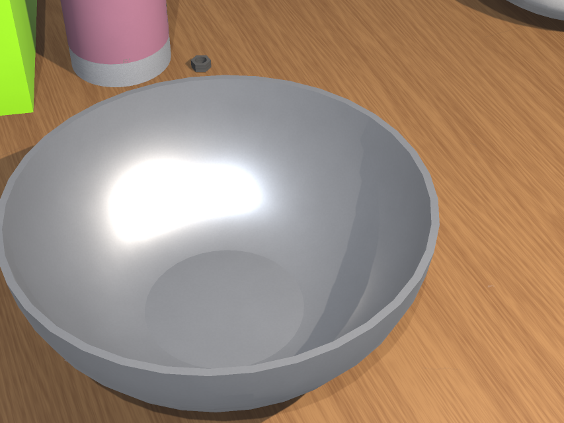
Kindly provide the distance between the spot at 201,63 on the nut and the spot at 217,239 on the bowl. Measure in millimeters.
about 141 mm
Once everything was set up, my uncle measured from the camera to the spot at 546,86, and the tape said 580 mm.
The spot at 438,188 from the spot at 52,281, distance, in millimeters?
about 202 mm
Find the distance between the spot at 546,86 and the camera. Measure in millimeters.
580 mm
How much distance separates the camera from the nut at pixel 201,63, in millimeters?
about 590 mm
